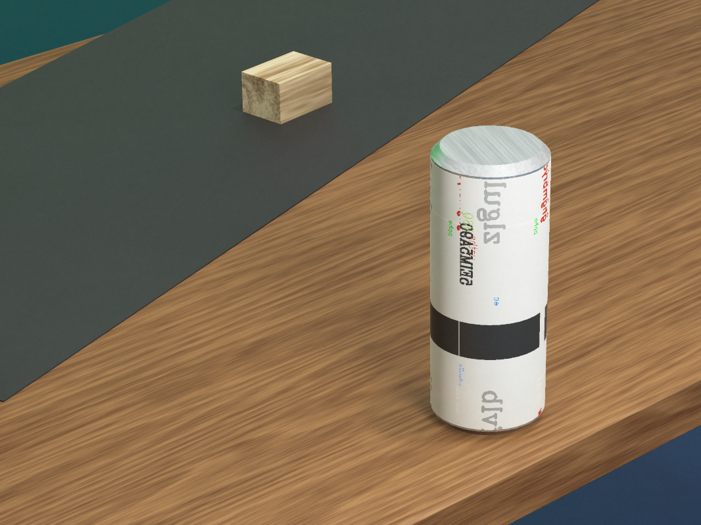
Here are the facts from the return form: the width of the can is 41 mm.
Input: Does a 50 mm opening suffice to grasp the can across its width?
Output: yes
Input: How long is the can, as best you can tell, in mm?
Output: 110
